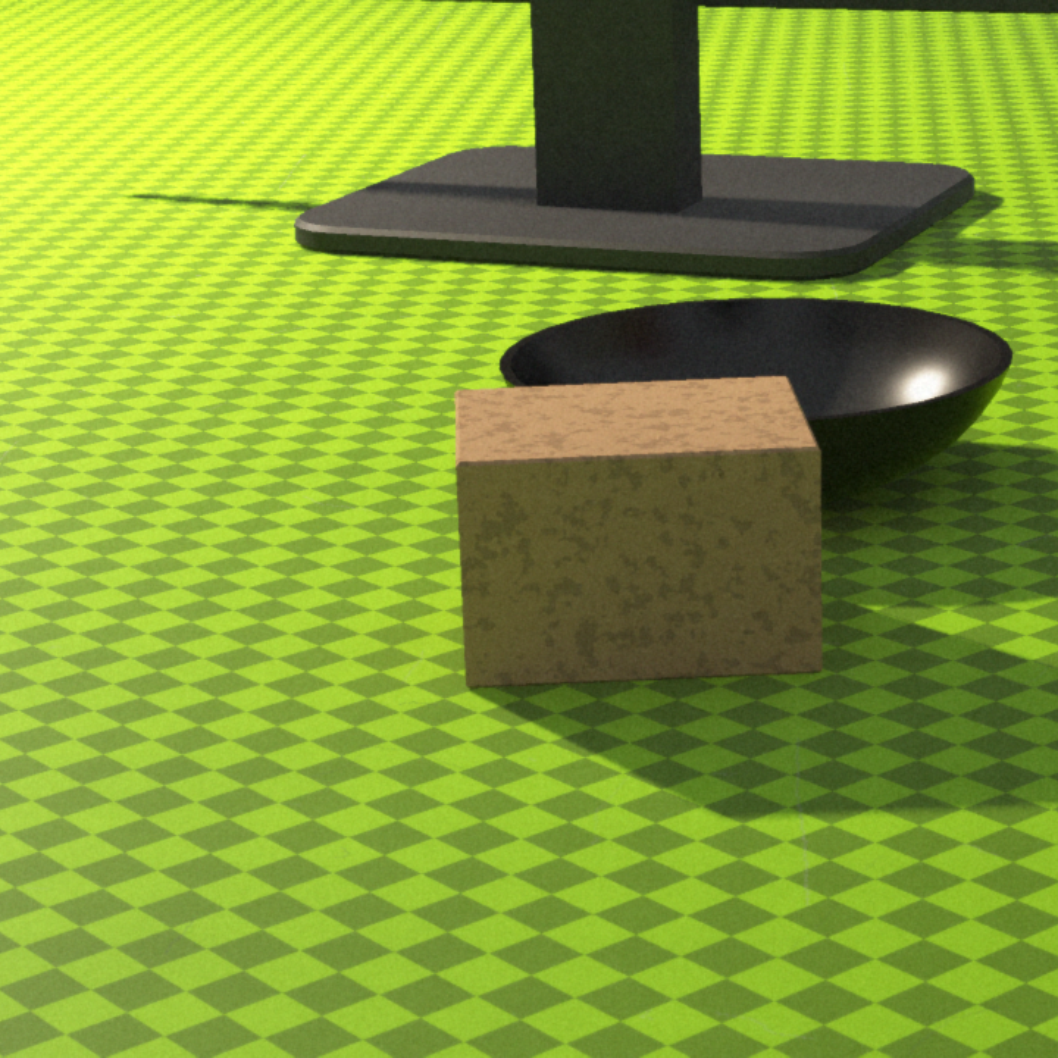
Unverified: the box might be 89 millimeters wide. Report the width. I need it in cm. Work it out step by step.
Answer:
Distance: about 63.0 cm
Endpoints: (458, 539), (820, 523)
Size in pixels = sqrt((820 - 458)^2 + (539 - 523)^2) = 362 px
Focal length: about 2990 px
Real size = distance * size in pixels / focal length = 63.0 * 362 / 2990 = 7.6 cm
